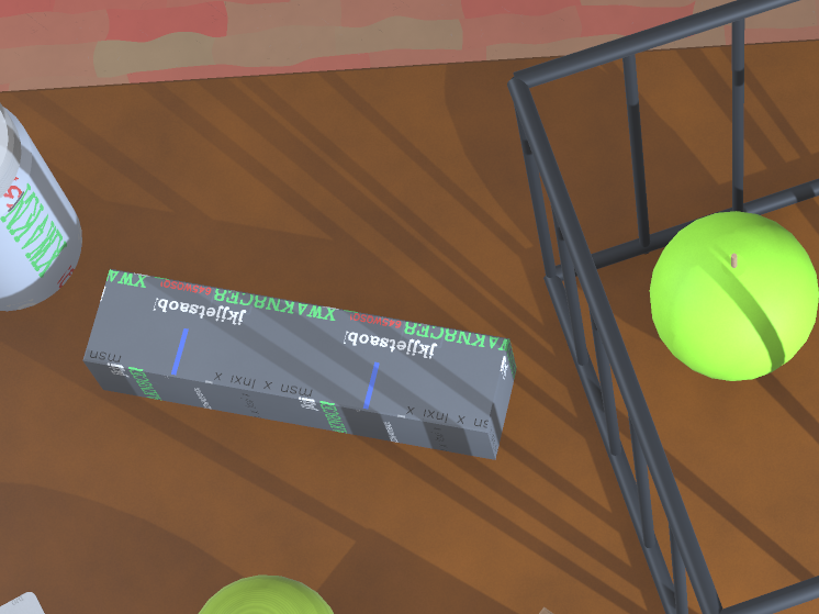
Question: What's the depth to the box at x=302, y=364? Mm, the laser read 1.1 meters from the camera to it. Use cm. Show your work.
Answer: Depth = 110.0 cm (given)
Answer: 110.0 cm
